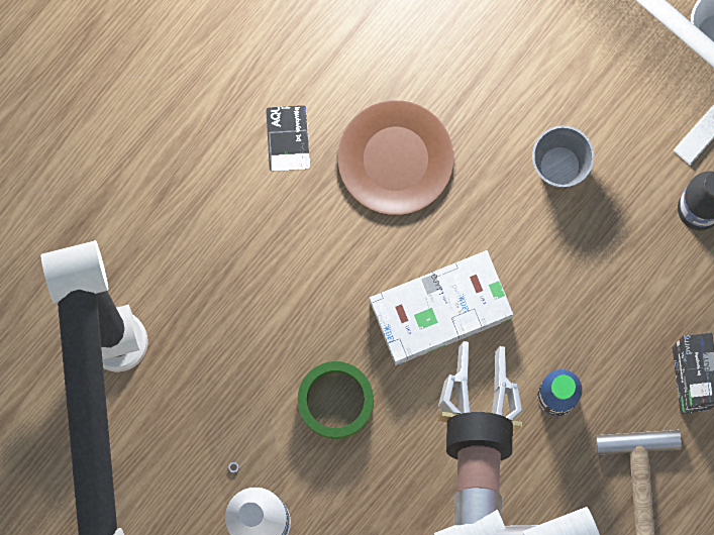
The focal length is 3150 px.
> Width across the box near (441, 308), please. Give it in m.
Around 0.09 m across.
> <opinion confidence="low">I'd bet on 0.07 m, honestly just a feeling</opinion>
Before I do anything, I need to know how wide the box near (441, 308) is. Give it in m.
0.09 m wide.
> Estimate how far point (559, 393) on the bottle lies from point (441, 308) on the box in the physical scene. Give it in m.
Straight line: 0.22 m.
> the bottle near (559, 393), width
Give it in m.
Looks like 0.05 m.
